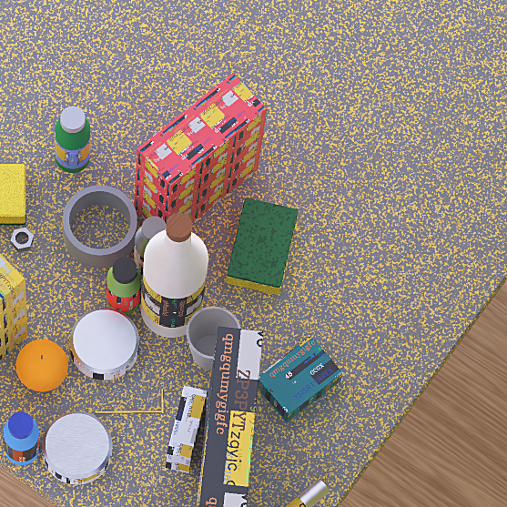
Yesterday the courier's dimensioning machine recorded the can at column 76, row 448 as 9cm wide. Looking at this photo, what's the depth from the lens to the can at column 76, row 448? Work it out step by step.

Real size ≈ 9.0 cm, as given
Edge pixels: (42, 448), (111, 448)
Size in the image = 111 - 42 = 69 px
Focal length ≈ 3100 px
Depth = focal length · real size / size in the image = 3100 · 9.0 / 69 = 404.3 cm
